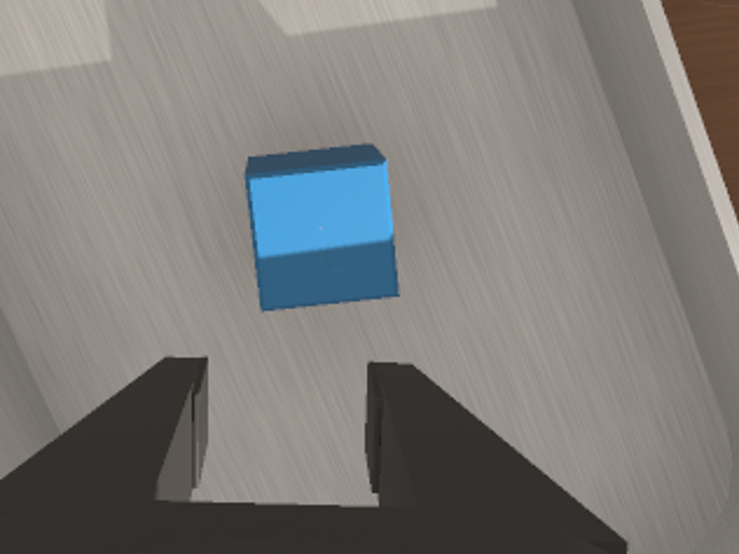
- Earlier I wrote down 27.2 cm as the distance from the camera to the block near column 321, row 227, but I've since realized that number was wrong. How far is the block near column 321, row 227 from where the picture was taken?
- 22.9 cm
